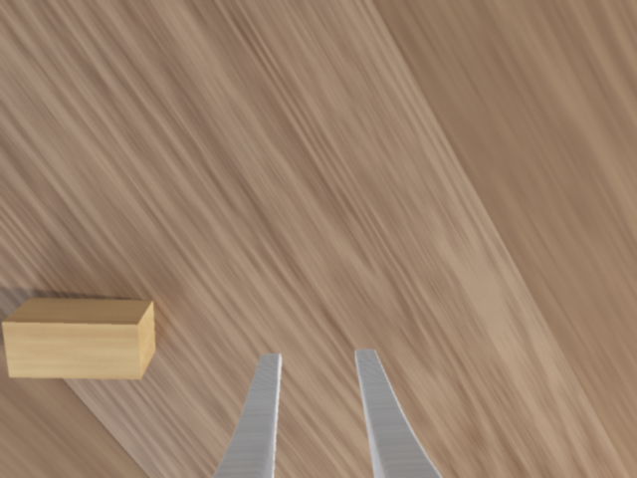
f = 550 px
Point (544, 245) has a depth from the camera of 25.9 centimeters.
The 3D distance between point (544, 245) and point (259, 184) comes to 13.7 centimeters.
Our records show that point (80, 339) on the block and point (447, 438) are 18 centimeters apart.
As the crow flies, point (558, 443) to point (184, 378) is 19 centimeters.
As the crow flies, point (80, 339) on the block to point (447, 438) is 18 centimeters.
